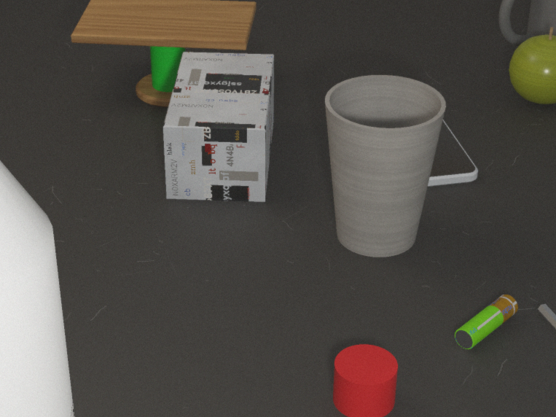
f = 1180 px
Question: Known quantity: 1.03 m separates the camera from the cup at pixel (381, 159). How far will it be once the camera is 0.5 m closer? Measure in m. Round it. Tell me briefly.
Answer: That comes to 0.53 m.

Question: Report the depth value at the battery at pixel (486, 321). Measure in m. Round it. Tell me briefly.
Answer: Depth: 0.99 m.

